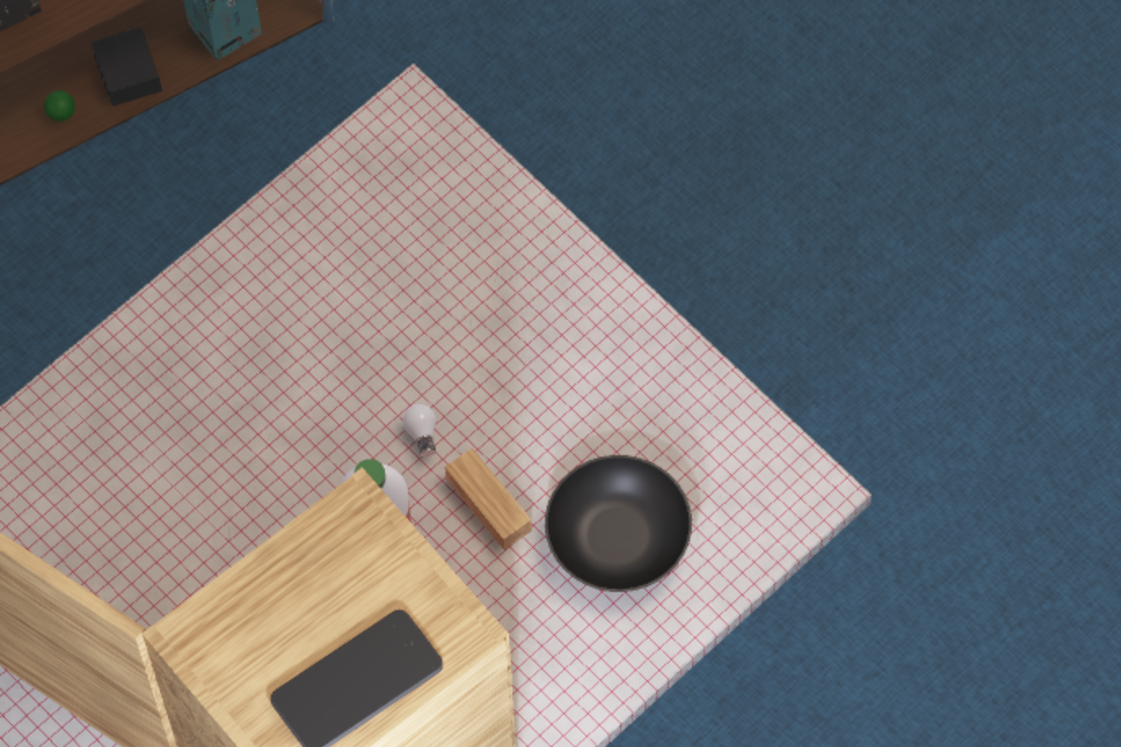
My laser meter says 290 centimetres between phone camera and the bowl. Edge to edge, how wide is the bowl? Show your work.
Depth = 290.0 cm (your figure)
Endpoints: (545, 523), (691, 523)
Apparent size = 691 - 545 = 146 px
Focal length: about 3940 px
Physical size = depth * apparent size / focal length = 290.0 * 146 / 3940 = 10.7 cm
